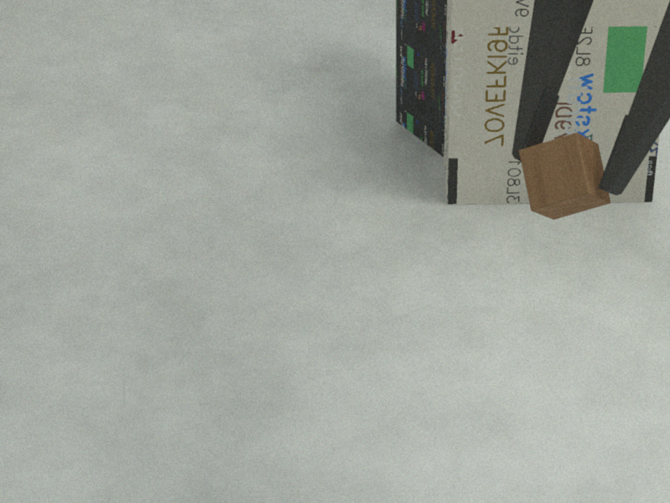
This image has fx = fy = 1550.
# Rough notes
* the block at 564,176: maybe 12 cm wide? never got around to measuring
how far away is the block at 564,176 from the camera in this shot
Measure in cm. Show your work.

Real span ≈ 3.5 cm
Edges: (526, 184), (603, 167)
Apparent span = √((603 - 526)² + (184 - 167)²) = 79 px
Depth = focal length · real span / apparent span = 1550 · 3.5 / 79 = 68.7 cm
